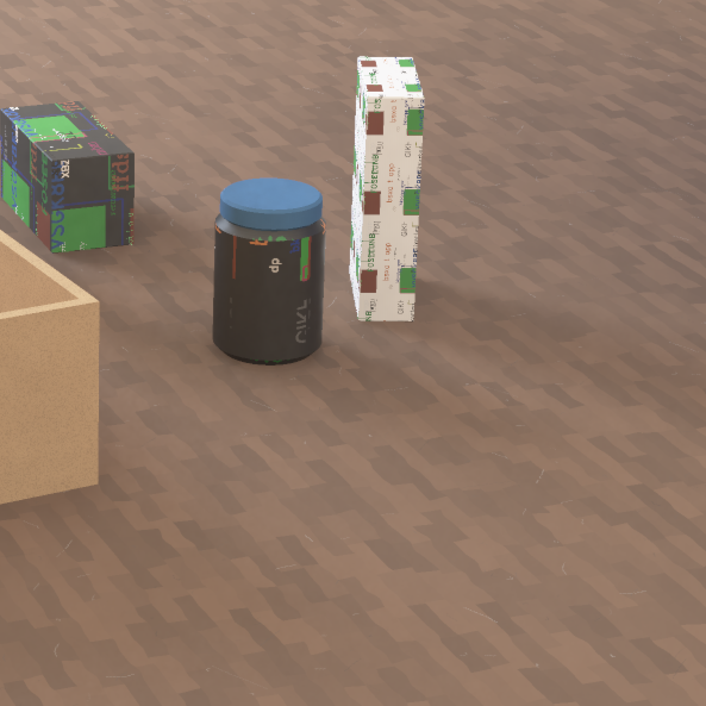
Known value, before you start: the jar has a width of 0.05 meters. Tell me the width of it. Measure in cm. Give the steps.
Real size ~ 5.0 cm (from the question)
No estimate is needed, so the answer is 5.0 cm.
